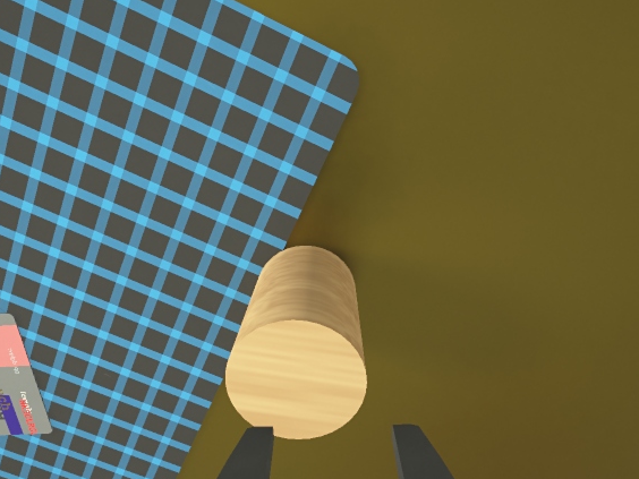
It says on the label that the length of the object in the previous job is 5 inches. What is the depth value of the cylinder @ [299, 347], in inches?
6.5 inches.
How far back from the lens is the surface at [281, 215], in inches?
9.2 inches.
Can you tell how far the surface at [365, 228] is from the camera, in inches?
9.3 inches.
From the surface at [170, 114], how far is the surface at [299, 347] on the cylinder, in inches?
5.1 inches.
